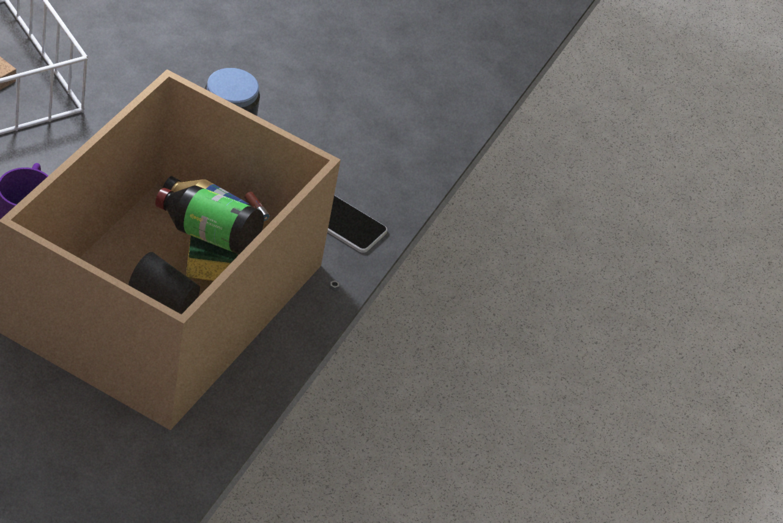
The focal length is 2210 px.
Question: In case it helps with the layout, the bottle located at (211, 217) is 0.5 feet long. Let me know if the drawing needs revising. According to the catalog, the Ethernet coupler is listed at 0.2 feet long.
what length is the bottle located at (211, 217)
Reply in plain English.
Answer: The stated value is 0.5 feet.

